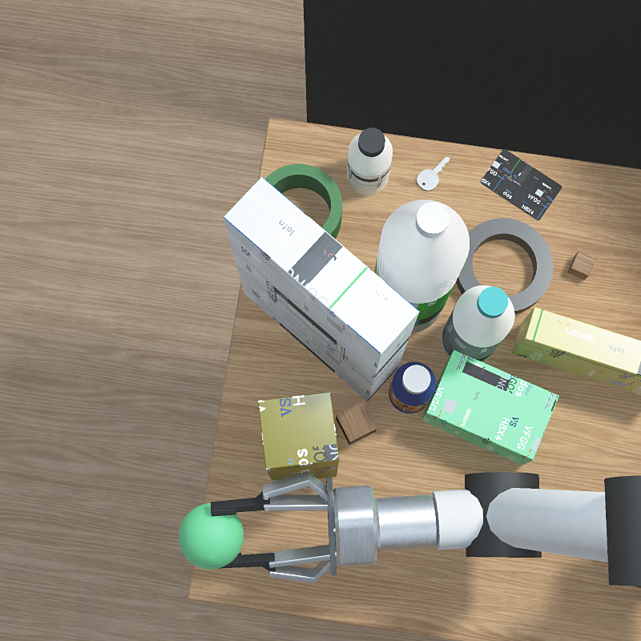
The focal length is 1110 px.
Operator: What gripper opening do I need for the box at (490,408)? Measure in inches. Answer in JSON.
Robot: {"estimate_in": 3.4}
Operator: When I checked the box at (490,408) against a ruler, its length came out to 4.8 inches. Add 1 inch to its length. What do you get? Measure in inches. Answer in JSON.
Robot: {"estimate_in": 5.8}
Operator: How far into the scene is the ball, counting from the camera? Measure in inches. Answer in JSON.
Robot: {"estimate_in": 41.9}
